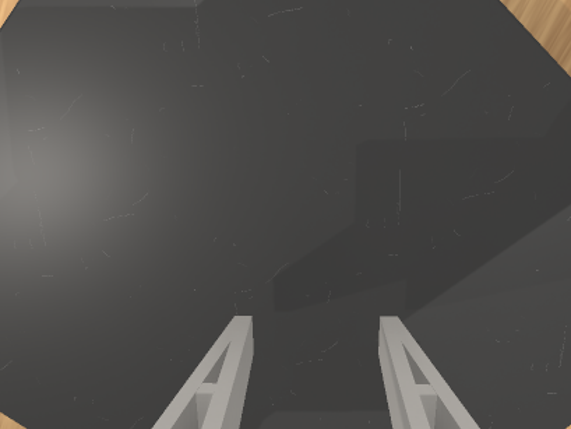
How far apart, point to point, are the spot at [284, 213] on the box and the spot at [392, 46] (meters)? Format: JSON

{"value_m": 0.046}

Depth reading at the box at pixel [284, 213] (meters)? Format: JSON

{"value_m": 0.127}

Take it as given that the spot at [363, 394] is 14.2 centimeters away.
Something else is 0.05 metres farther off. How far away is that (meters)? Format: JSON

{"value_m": 0.192}

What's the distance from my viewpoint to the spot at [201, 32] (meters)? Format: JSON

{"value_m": 0.116}

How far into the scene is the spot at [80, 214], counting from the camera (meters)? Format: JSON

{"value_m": 0.129}

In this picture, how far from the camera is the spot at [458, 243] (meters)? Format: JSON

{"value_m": 0.128}

